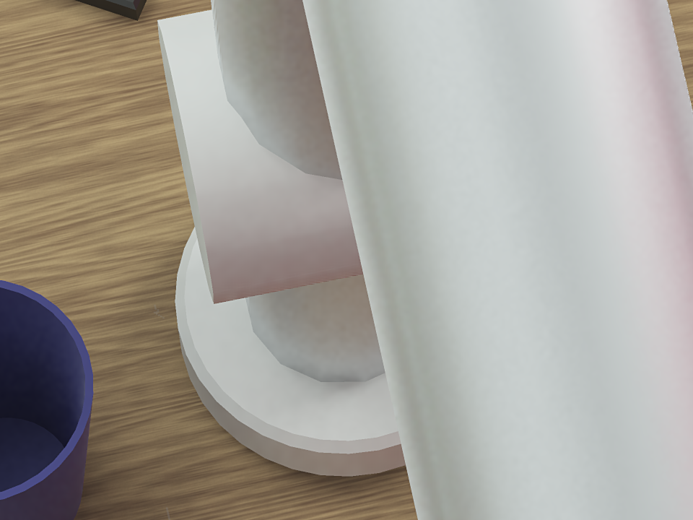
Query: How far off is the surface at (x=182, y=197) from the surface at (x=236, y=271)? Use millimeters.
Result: 228 mm
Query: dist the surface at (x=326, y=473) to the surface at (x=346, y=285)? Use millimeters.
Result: 131 mm
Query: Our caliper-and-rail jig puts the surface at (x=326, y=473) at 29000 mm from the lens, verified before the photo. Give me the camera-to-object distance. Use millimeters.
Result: That 29000 mm doesn't fit this picture. I'd estimate 1321 mm.
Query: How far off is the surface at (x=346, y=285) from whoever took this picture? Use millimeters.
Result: 1215 mm
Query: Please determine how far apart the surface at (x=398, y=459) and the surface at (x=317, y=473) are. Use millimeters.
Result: 34 mm
